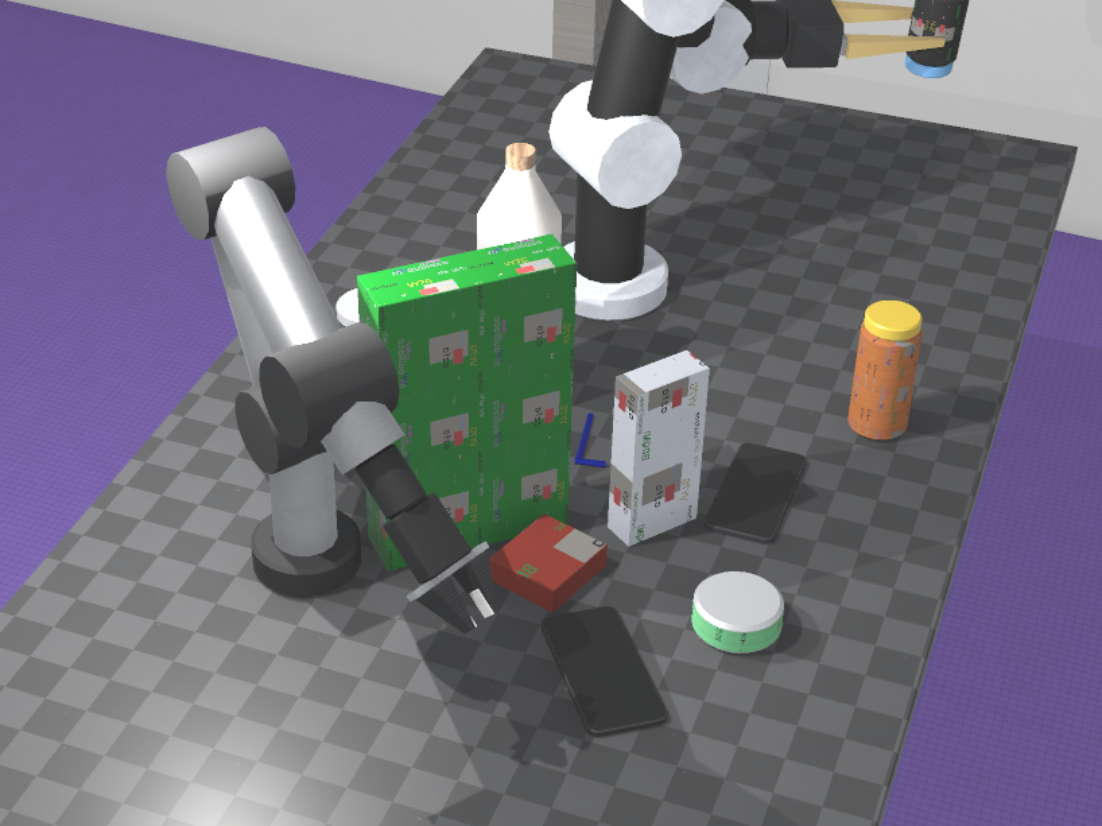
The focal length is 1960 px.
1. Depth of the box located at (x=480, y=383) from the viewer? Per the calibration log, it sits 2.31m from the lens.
Based on your figure, 2.31m.
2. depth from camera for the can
The depth is 2.29m.
